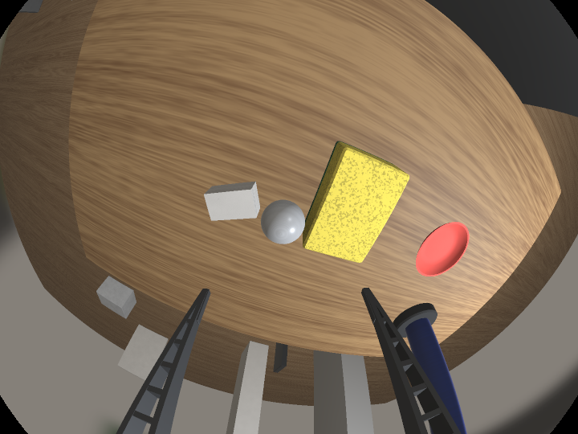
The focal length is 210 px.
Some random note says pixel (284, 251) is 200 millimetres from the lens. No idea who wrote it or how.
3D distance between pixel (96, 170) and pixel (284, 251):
299 millimetres
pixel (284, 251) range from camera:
257 millimetres
